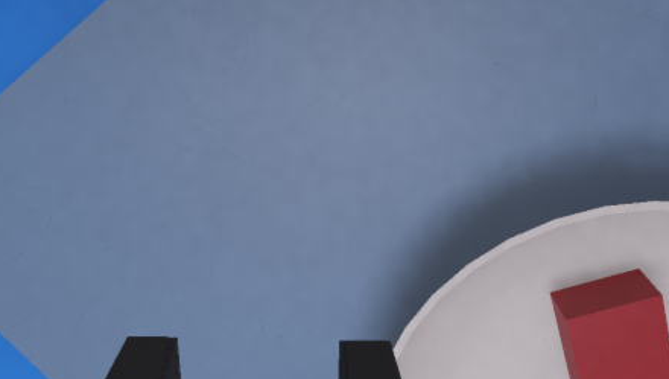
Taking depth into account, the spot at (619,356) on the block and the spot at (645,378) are 0.015 metres apart.
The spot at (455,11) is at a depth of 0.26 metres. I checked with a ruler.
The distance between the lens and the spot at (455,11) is 0.26 metres.
